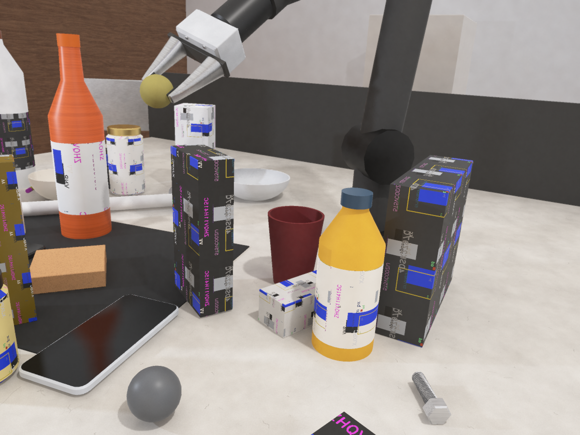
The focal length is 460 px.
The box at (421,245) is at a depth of 459 mm.
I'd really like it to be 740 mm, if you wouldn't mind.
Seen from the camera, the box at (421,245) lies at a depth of 459 mm.
